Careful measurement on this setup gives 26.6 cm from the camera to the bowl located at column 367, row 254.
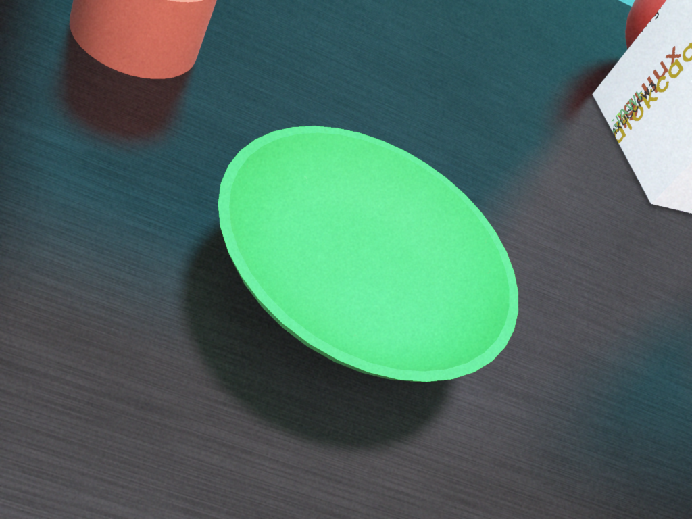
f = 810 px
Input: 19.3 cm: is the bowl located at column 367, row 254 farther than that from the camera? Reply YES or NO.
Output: YES
